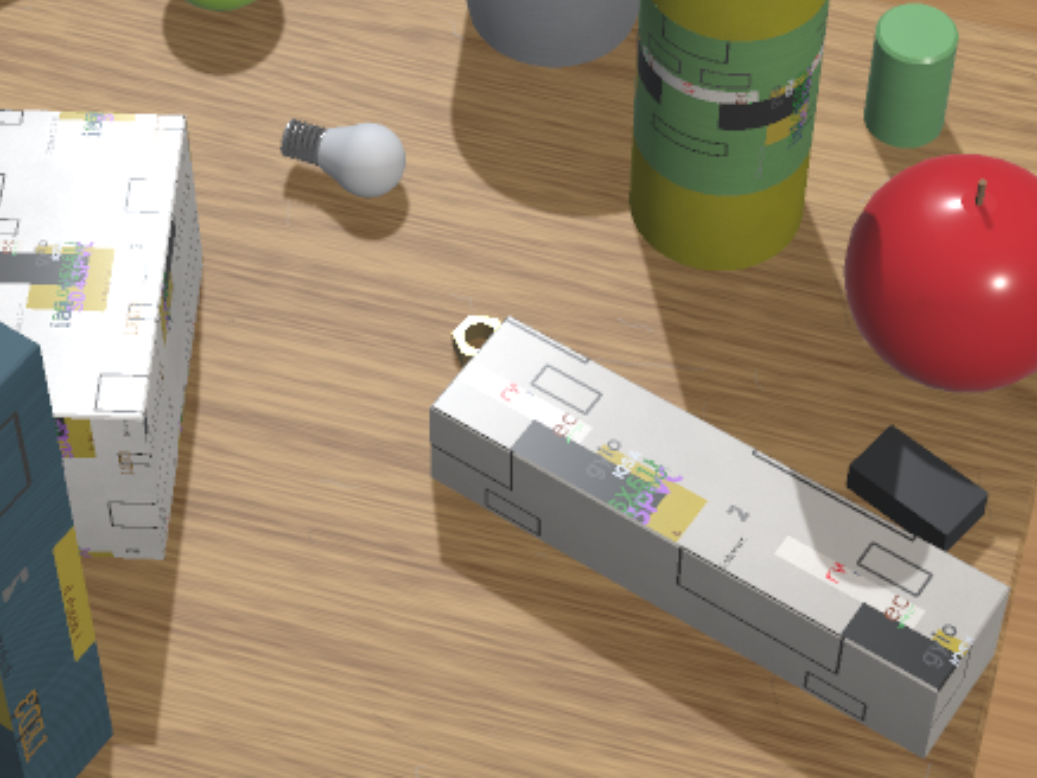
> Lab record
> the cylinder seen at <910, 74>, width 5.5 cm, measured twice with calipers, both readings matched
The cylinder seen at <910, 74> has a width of 5.5 cm.
